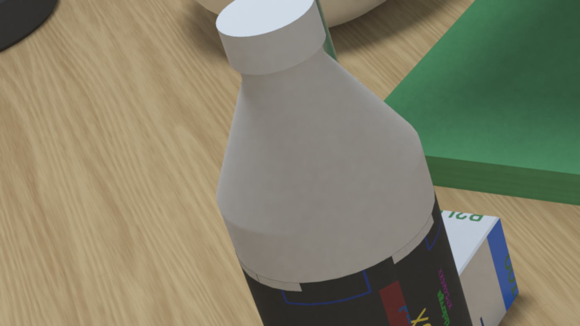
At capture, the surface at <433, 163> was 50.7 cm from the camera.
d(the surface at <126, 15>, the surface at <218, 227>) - 21.1 cm.
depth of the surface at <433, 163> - 50.7 cm.
